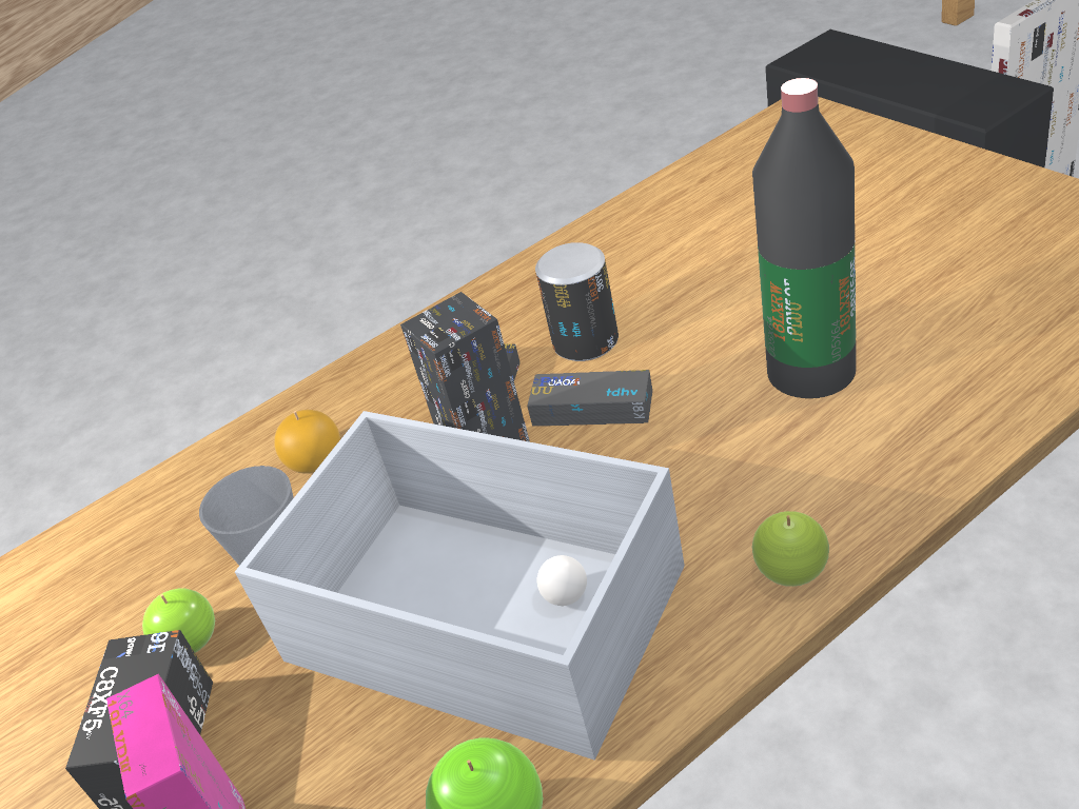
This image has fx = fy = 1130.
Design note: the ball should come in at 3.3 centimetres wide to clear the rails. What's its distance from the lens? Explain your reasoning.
Actual size ≈ 4.1 cm
Edges: (537, 580), (586, 580)
Size in pixels = 586 - 537 = 49 px
Depth = focal length · actual size / size in pixels = 1130 · 4.1 / 49 = 94.6 cm
